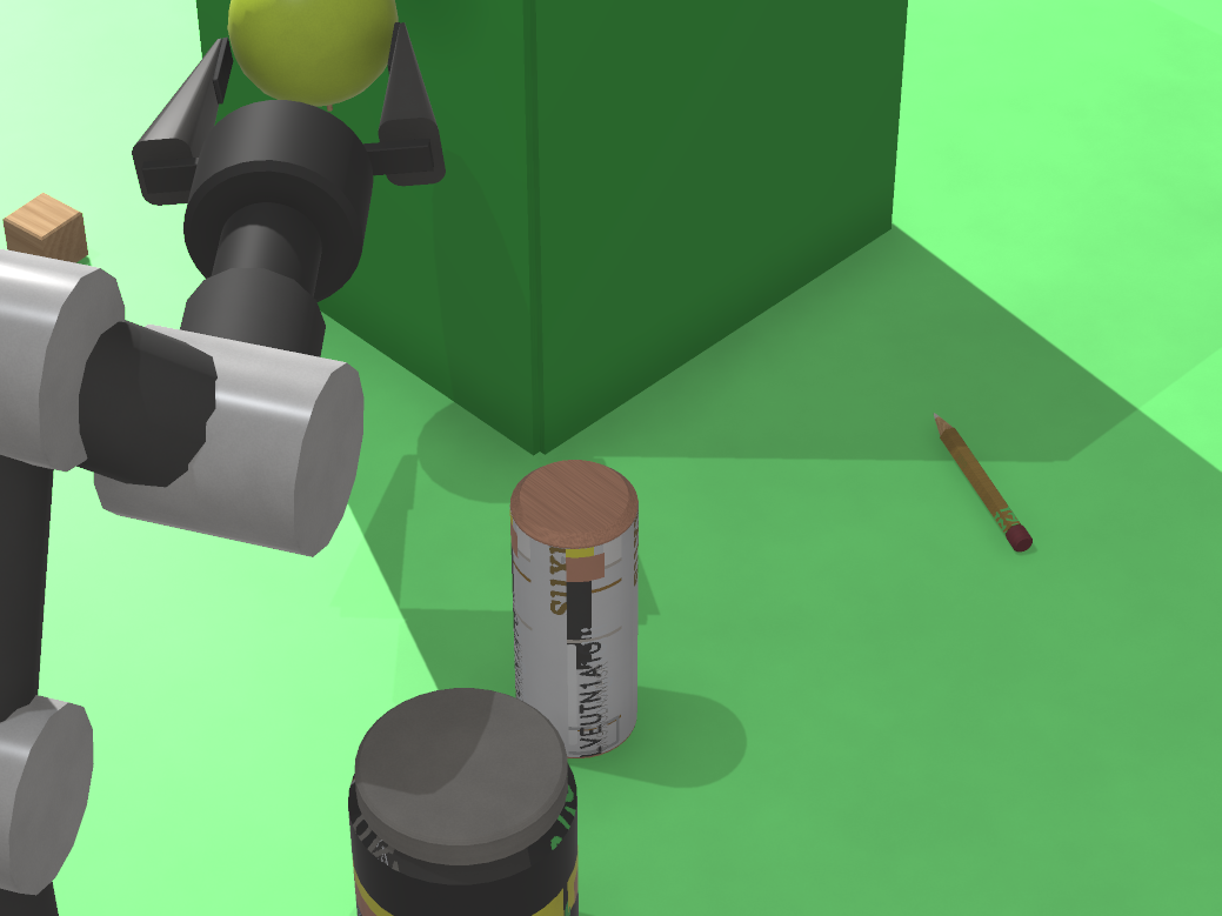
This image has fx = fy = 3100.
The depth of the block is 159.8 cm.
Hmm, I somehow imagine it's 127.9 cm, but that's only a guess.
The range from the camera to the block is 159.8 cm.
